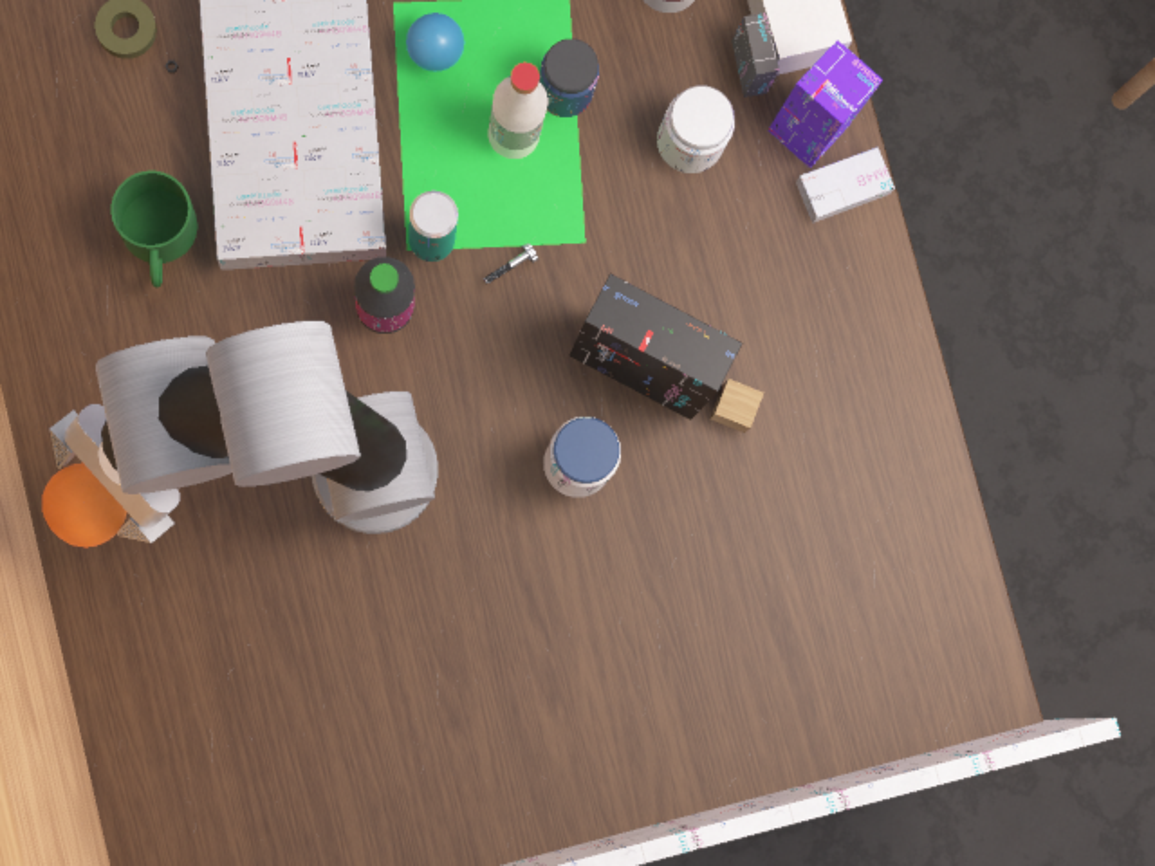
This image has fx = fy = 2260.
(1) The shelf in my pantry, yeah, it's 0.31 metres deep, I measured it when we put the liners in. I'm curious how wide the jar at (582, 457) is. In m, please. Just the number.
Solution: 0.07
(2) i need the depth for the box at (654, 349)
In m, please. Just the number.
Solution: 2.38
